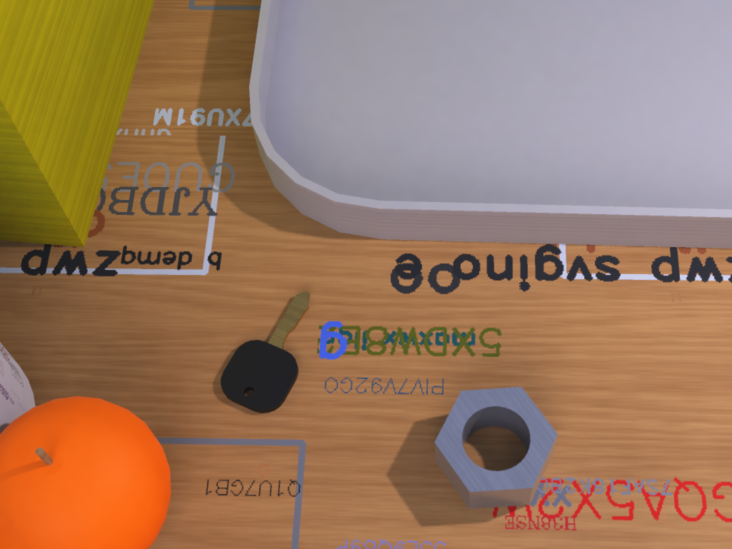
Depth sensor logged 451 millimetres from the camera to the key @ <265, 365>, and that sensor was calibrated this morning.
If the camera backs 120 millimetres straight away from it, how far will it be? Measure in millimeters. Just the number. 571
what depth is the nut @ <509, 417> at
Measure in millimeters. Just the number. 424
